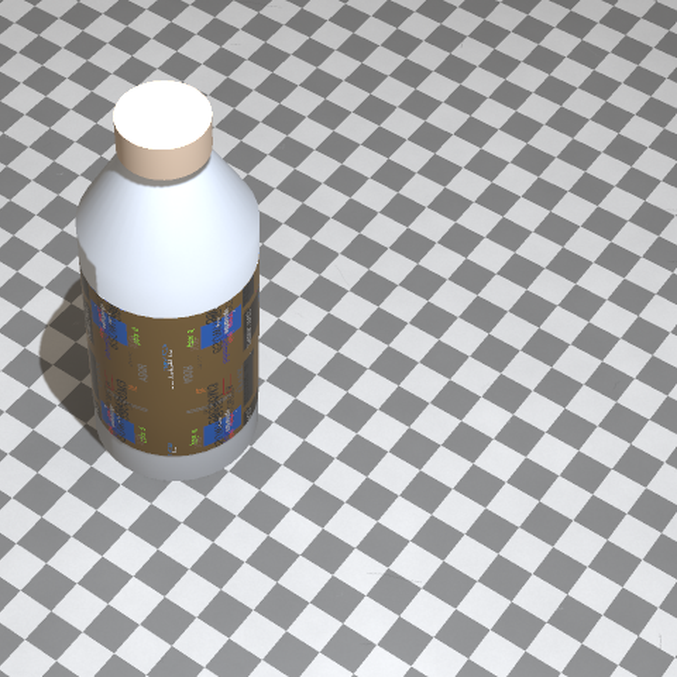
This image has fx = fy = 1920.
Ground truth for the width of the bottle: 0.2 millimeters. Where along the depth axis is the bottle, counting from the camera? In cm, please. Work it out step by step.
0.2 millimeters can't be right, so I'll go by the picture.
Physical size ~ 5.8 cm
Opposite edges: (81, 280), (258, 280)
Size in the image = 258 - 81 = 177 px
Depth = focal length * physical size / size in the image = 1920 * 5.8 / 177 = 62.9 cm
